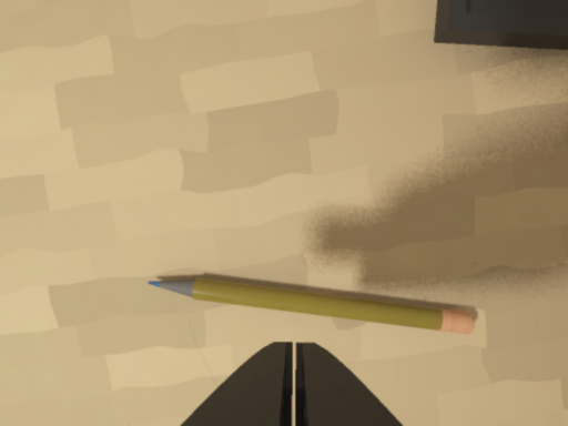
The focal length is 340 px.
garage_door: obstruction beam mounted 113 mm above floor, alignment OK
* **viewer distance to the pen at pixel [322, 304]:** 131 mm
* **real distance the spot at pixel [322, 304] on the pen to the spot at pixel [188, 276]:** 55 mm
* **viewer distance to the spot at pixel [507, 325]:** 140 mm
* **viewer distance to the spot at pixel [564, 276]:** 138 mm
